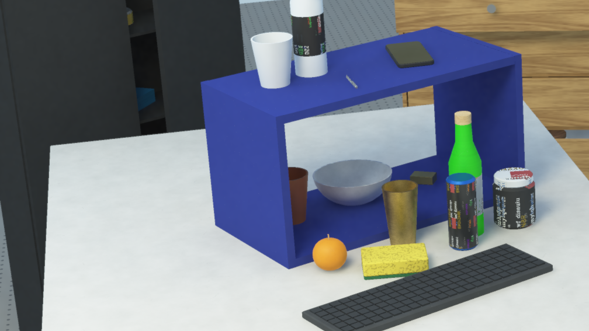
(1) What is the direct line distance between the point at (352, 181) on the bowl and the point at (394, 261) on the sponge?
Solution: roughly 0.41 m
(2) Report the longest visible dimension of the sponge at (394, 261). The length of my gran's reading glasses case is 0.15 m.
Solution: roughly 0.12 m
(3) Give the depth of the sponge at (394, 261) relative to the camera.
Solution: roughly 2.99 m
